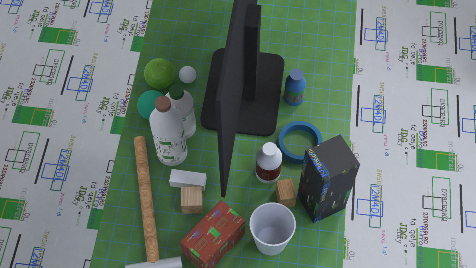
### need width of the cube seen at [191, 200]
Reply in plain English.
For the cube seen at [191, 200], the width is 4.3 cm.

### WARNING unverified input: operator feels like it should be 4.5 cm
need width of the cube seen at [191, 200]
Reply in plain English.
The physical width of the cube seen at [191, 200] comes out to 4.3 cm.

